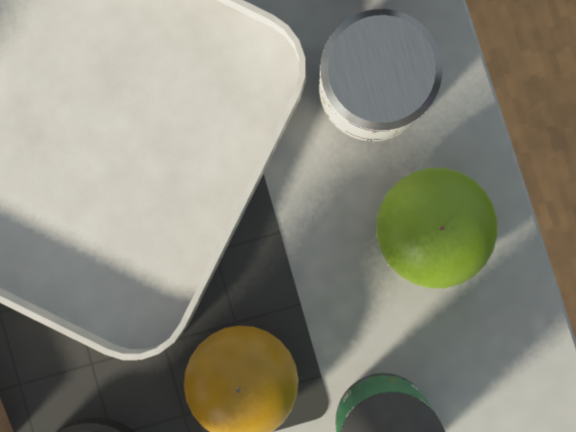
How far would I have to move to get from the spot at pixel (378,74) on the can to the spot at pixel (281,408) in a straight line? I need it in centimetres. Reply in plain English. Straight-line distance, the spot at pixel (378,74) on the can to the spot at pixel (281,408): 20.7 centimetres.
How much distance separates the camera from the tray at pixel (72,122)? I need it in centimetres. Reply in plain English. The distance between the lens and the tray at pixel (72,122) is 95.3 centimetres.
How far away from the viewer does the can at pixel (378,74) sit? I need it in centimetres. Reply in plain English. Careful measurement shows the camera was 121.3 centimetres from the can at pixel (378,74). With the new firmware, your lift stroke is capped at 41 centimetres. The can at pixel (378,74) is at a depth of 121.3 centimetres.
